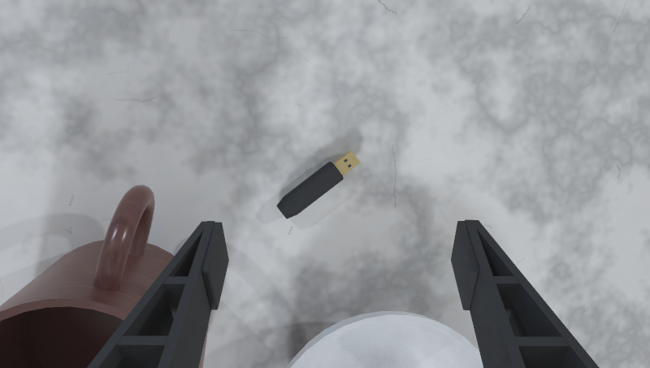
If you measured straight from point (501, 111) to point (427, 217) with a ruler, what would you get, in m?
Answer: 0.073
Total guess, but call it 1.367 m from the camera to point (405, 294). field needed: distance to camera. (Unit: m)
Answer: 0.295
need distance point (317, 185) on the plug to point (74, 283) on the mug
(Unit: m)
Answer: 0.123
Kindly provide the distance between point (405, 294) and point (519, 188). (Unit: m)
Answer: 0.091
